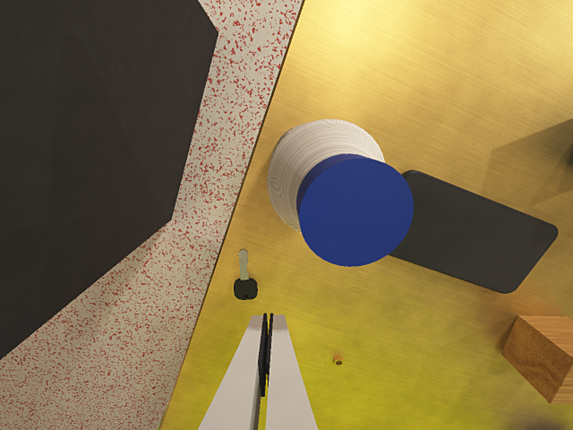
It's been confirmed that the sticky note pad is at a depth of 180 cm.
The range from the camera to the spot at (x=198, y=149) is 102 cm.
